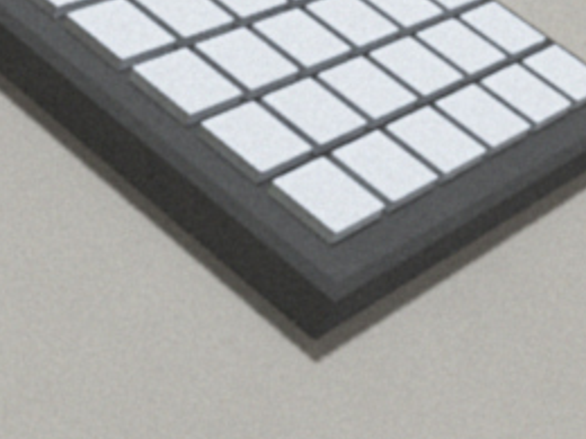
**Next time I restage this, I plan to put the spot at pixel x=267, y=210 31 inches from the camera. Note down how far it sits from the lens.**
approximately 11.1 inches

